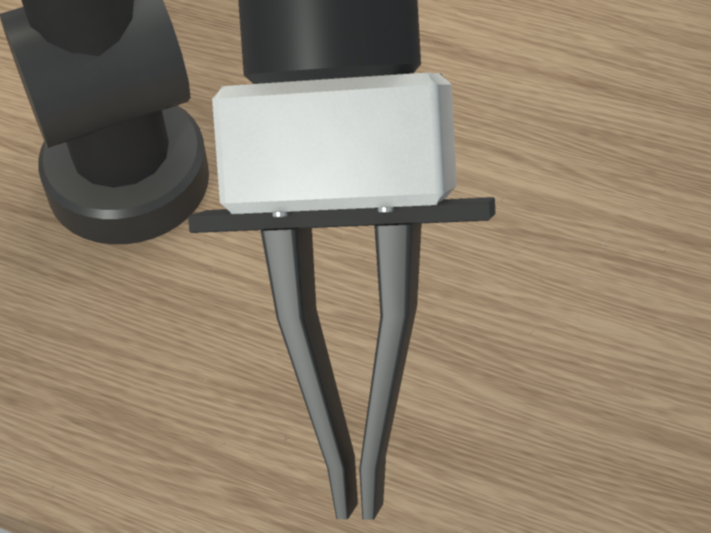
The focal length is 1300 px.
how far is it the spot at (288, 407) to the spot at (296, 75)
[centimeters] 41.1
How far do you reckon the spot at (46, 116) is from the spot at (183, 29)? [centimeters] 24.2
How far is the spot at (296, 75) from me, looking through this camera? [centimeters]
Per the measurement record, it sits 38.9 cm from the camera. 38.9
